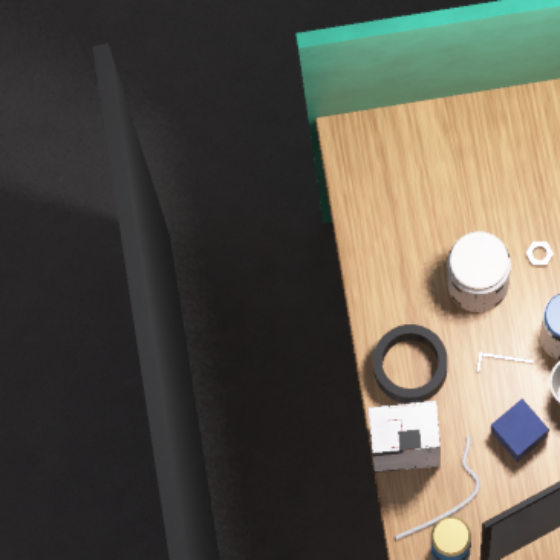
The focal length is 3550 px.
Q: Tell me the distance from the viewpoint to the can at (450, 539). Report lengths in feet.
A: 15.2
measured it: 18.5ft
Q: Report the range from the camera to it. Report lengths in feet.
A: 18.5
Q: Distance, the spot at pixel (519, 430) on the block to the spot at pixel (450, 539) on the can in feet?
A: 0.8
